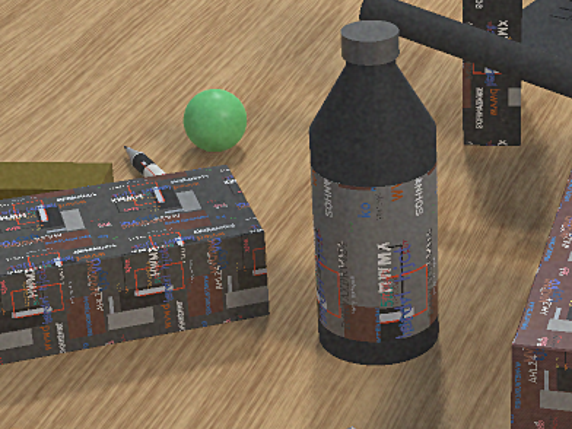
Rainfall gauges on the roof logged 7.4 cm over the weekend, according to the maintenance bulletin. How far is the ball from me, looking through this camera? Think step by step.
Real span ≈ 4.1 cm
Opposite edges: (184, 120), (245, 120)
Apparent span = 245 - 184 = 61 px
Focal length ≈ 1730 px
Distance from the camera = focal length × real span / apparent span = 1730 × 4.1 / 61 = 116.3 cm
